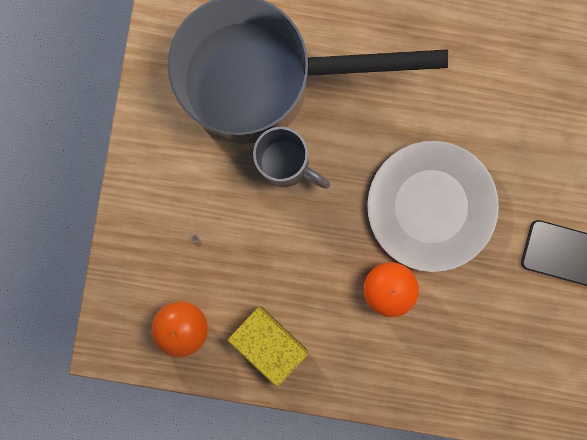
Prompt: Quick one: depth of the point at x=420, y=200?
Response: It's about 91.8 cm away.

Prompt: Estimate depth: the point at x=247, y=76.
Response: About 92.9 cm.

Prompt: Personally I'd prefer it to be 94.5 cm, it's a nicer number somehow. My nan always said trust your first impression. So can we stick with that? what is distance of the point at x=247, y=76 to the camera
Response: The point at x=247, y=76 sits about 92.9 cm away.

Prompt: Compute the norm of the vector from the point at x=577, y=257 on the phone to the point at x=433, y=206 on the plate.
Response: 20.2 cm

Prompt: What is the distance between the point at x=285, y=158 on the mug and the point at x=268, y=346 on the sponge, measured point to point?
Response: Somewhere around 24.7 cm.

